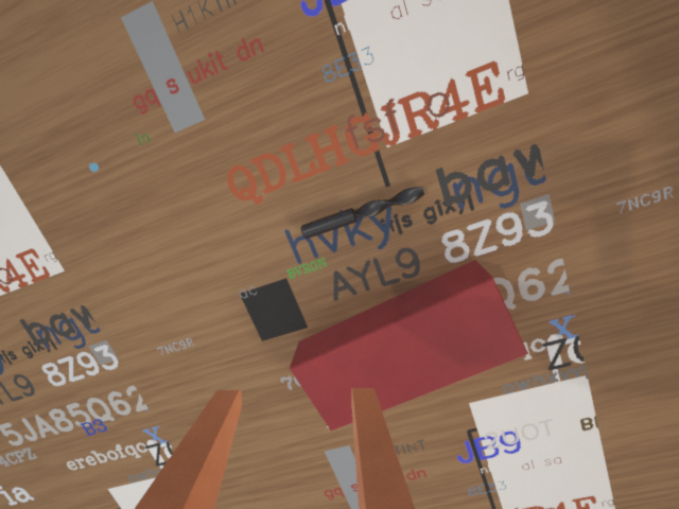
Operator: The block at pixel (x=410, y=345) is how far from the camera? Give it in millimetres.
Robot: About 190 millimetres
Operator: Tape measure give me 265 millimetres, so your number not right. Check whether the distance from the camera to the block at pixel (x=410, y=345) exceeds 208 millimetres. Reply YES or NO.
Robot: YES
